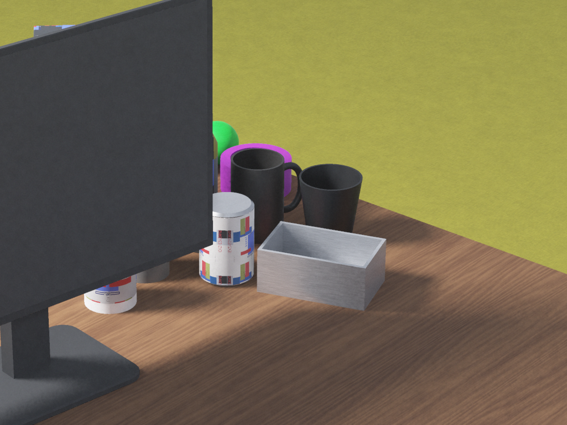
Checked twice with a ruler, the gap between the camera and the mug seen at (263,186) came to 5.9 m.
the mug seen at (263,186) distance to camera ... 5.9 m
